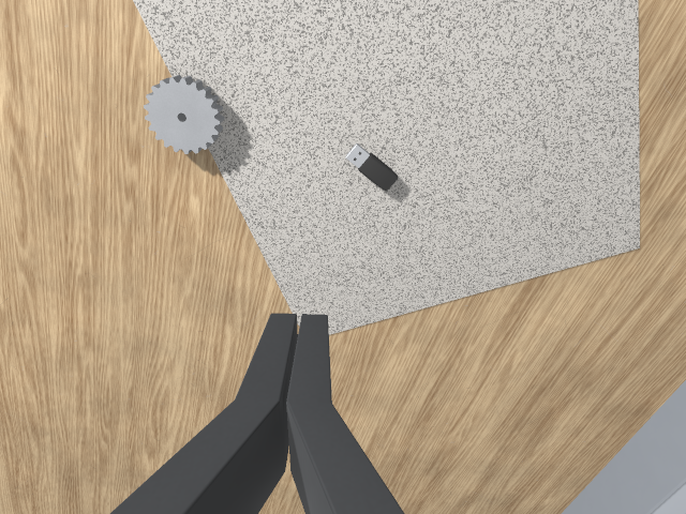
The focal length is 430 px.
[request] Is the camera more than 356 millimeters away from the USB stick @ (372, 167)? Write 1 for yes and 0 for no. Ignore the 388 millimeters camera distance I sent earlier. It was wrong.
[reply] 0.
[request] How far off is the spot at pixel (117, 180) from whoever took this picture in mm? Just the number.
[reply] 305
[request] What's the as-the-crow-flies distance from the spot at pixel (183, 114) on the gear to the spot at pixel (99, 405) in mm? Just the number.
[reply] 307
